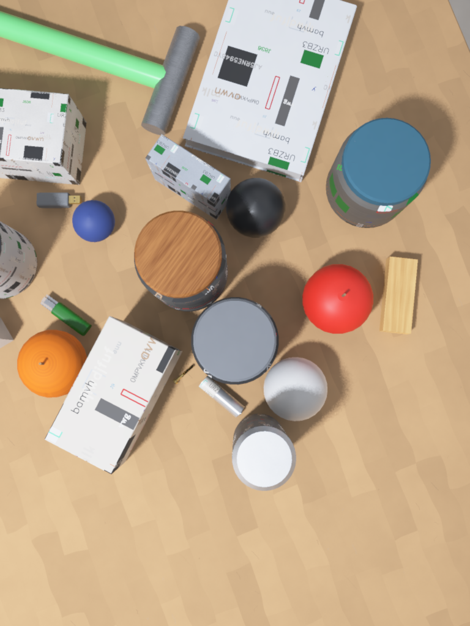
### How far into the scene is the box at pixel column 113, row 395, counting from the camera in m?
About 0.591 m.

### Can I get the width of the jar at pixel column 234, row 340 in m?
About 0.078 m.

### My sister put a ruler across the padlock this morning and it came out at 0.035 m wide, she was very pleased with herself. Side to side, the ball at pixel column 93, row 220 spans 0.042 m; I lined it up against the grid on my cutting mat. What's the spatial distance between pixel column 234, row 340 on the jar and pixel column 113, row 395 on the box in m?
About 0.126 m.

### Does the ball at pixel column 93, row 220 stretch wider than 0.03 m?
Yep.

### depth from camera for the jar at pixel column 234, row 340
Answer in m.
About 0.58 m.

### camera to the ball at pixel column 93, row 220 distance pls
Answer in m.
About 0.644 m.

